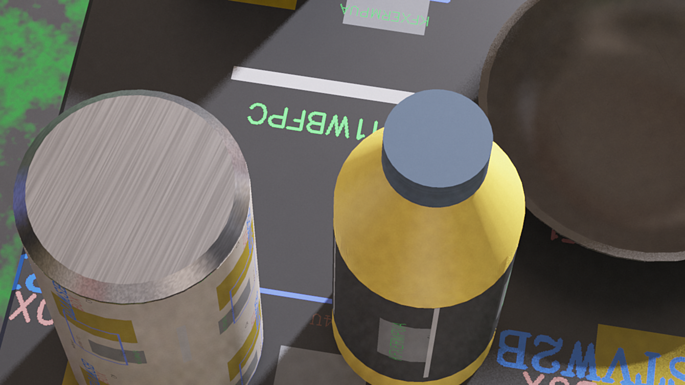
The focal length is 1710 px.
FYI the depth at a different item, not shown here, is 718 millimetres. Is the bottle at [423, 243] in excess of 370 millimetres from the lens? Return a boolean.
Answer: true
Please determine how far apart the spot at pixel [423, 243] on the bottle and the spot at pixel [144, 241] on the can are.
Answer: 78 millimetres
